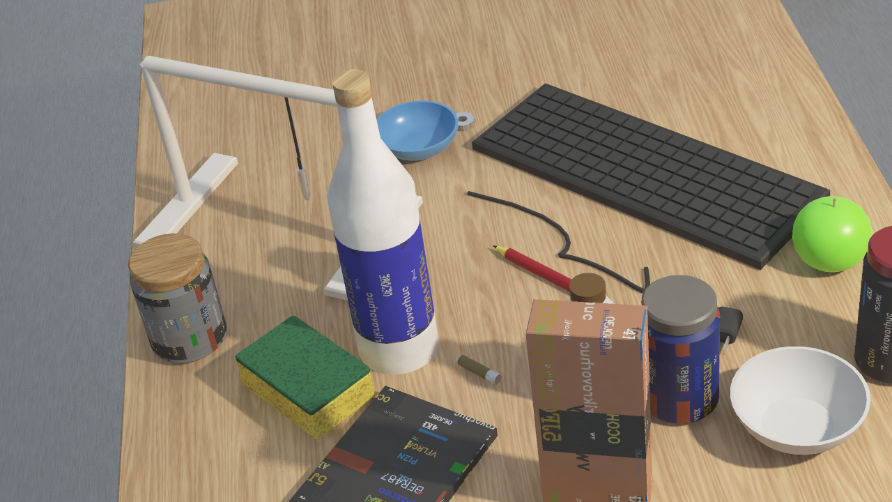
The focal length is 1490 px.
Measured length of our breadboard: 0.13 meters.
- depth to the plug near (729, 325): 1.35 meters
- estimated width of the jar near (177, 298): 0.07 meters
